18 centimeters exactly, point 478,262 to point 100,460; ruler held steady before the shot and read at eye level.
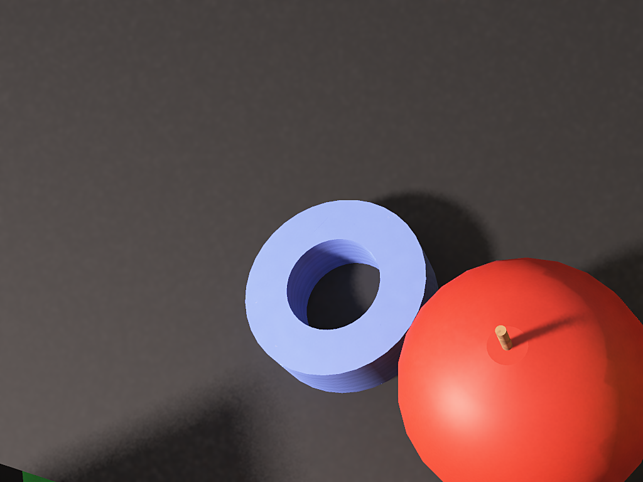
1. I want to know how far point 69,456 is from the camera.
about 36.1 centimeters
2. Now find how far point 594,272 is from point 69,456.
about 23.2 centimeters
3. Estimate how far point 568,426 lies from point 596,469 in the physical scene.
about 1.8 centimeters
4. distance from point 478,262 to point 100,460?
18 centimeters
